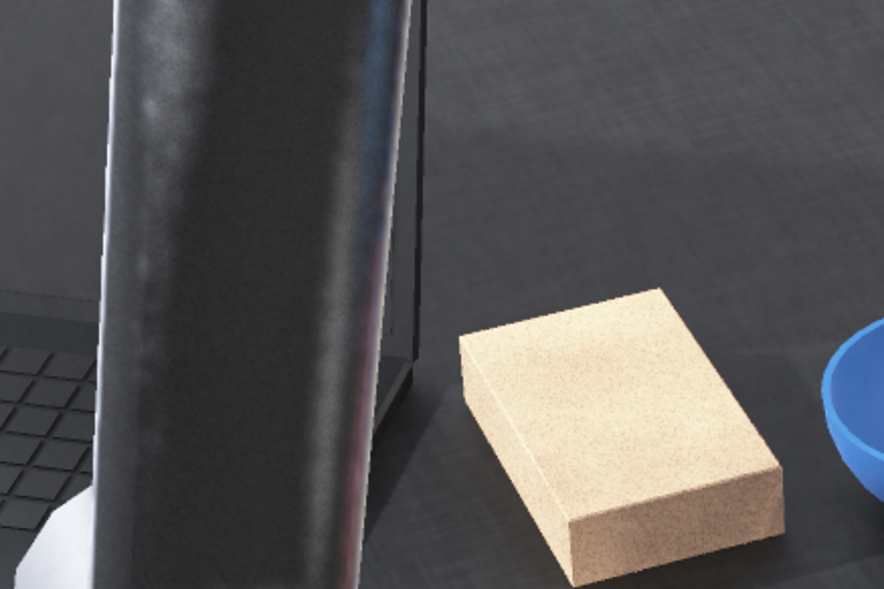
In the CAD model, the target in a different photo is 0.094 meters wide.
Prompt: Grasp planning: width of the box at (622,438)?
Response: It's about 0.09 meters across.

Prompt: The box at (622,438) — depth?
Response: Its depth is about 1.45 meters.

